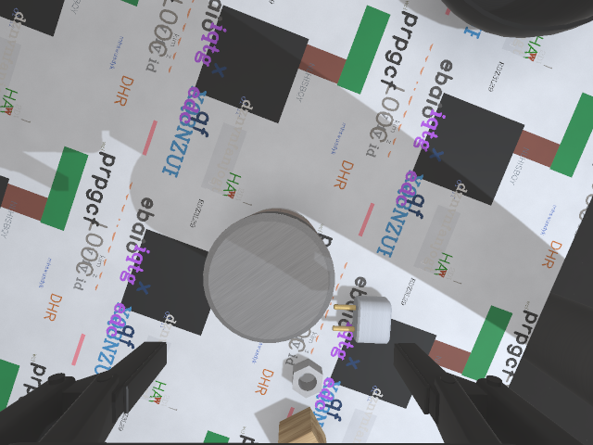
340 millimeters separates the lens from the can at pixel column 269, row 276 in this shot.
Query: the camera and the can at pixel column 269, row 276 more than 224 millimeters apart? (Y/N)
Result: Y
